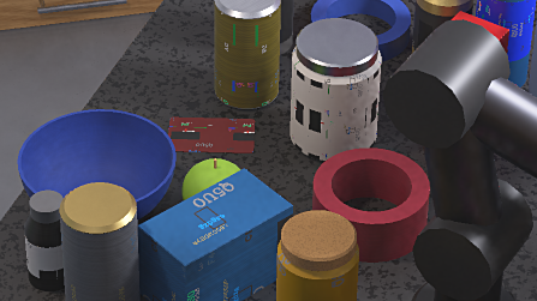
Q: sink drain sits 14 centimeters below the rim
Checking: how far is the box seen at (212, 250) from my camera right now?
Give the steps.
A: Real size: about 15.8 cm
Edges: (139, 292), (289, 204)
Size in the image = sqrt((289 - 139)^2 + (292 - 204)^2) = 174 px
Focal length: about 1930 px
Depth = focal length * real size / size in the image = 1930 * 15.8 / 174 = 175.3 cm
